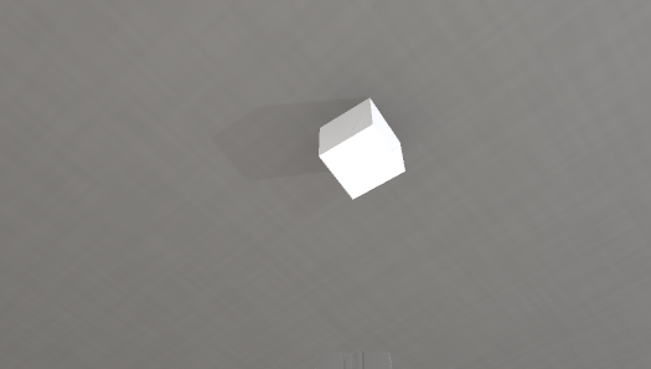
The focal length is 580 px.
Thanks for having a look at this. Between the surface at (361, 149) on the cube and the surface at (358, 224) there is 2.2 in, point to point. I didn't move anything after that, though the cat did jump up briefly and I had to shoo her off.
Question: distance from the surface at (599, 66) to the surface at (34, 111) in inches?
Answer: 8.4 in

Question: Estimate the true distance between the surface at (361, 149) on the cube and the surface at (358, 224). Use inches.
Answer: 2.2 in

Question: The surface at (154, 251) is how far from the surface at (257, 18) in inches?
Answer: 4.7 in

